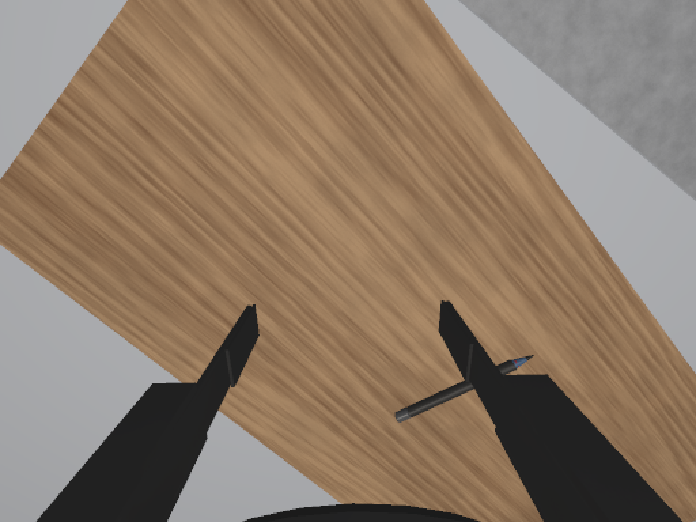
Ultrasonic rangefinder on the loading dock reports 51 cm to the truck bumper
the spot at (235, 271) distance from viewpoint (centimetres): 22.5
